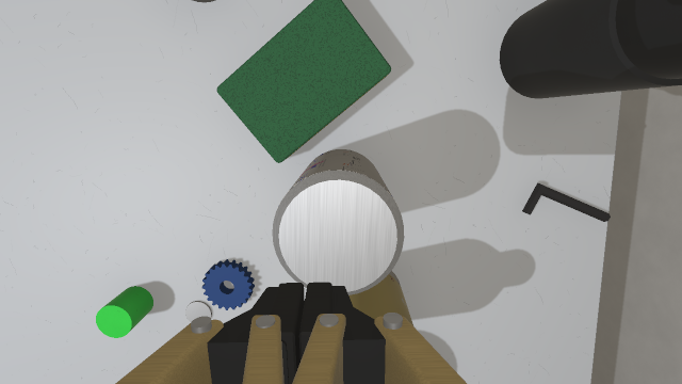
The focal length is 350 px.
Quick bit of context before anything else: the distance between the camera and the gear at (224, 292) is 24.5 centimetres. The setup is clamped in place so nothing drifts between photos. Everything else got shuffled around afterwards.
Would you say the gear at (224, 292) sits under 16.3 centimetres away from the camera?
no
